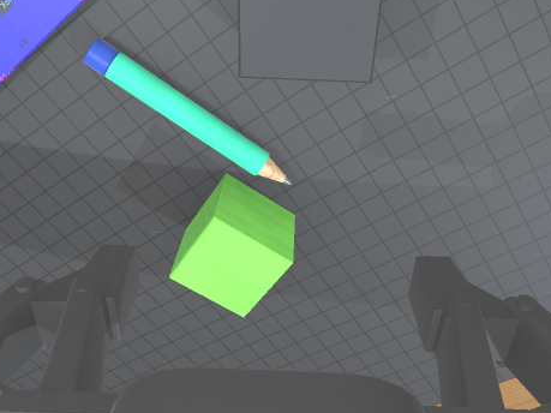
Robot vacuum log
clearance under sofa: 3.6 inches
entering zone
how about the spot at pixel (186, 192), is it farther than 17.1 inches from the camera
no
